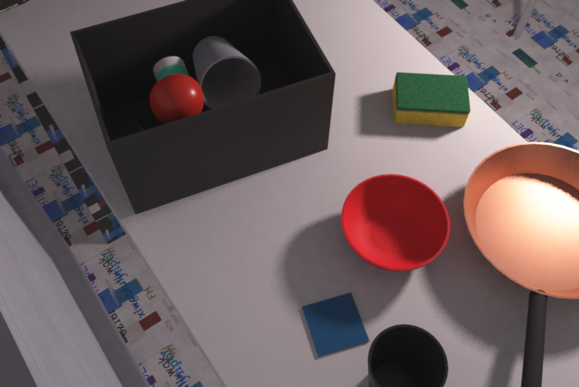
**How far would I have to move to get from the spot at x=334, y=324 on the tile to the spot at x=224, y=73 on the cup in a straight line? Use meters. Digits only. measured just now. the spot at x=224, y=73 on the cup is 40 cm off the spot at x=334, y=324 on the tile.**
0.4

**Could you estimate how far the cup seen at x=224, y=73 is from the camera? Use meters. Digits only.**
0.923

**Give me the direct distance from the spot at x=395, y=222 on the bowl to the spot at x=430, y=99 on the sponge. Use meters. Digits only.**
0.206

